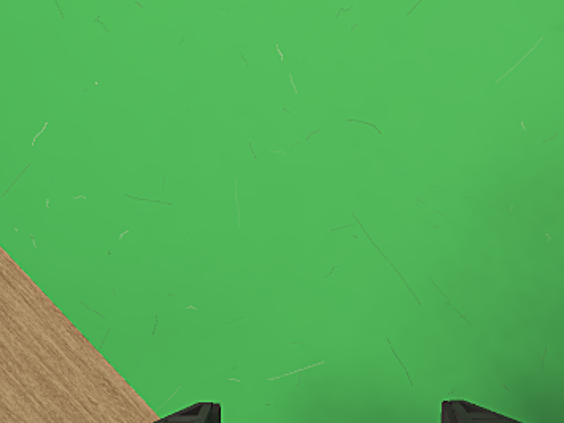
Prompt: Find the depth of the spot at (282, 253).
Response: Around 259 mm.

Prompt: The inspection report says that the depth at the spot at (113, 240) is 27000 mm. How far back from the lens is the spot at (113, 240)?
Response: 27000 mm can't be right. It looks like about 286 mm.

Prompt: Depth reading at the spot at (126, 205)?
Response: Around 280 mm.

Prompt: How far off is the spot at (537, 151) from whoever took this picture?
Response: Around 219 mm.

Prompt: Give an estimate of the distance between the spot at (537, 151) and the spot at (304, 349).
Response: Around 121 mm.

